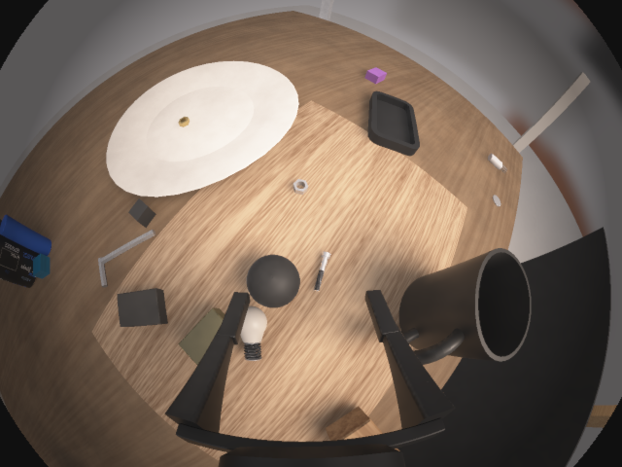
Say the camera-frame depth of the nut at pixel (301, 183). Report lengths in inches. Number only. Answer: 8.2
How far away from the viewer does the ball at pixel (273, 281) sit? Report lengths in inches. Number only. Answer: 5.4
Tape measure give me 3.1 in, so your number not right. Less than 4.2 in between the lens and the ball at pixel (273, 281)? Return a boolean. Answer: True
